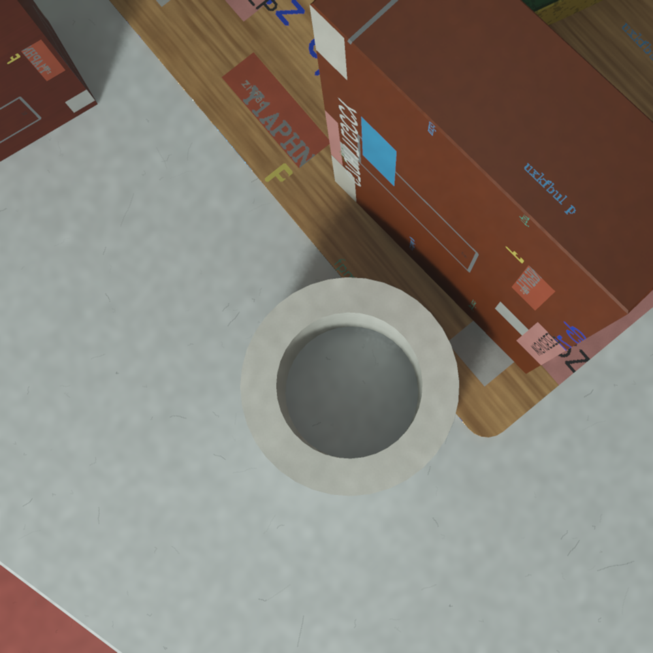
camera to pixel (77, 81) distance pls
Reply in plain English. That's 506 millimetres.
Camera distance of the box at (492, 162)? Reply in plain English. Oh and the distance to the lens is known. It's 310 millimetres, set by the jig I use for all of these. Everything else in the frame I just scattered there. It's 310 millimetres away.
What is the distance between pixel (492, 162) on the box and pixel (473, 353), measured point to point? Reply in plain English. Straight line: 212 millimetres.
